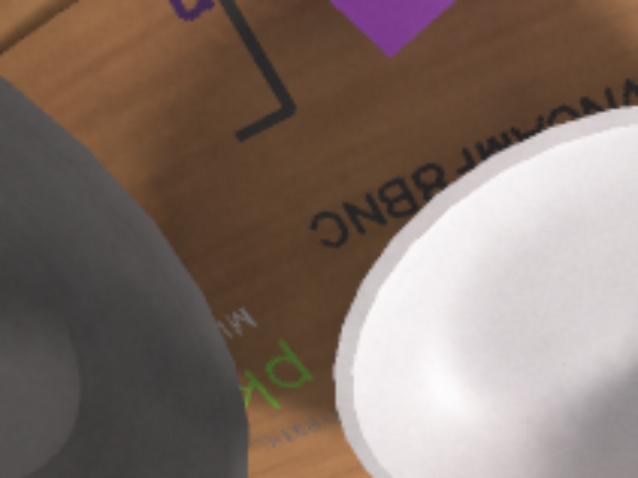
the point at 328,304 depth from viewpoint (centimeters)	14
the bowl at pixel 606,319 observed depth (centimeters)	13.8
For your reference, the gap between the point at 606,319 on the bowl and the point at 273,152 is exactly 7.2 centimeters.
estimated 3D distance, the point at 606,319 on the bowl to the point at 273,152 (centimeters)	7.2
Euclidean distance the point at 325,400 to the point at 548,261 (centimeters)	5.6
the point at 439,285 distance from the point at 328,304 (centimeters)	2.2
